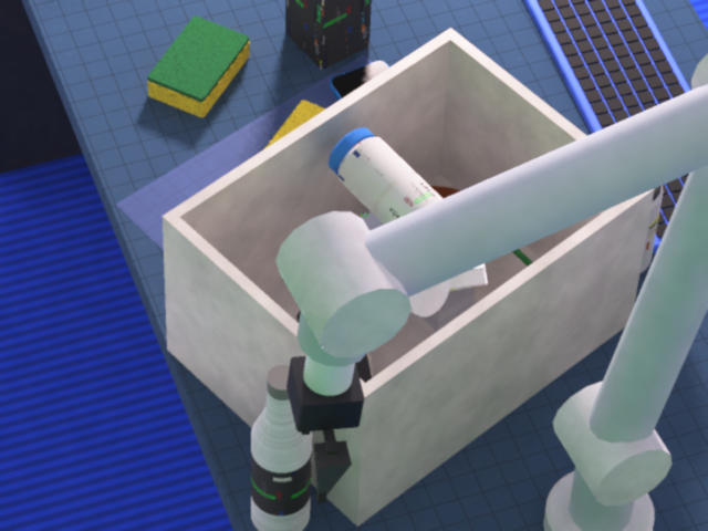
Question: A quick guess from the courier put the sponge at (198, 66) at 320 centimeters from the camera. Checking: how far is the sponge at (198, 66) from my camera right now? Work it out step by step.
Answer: Real size ≈ 8.1 cm
Endpoints: (170, 45), (226, 87)
Apparent size = √((226 − 170)² + (87 − 45)²) = 70 px
Focal length ≈ 2810 px
Distance = focal length × real size ÷ apparent size = 2810 × 8.1 ÷ 70 = 325.2 cm
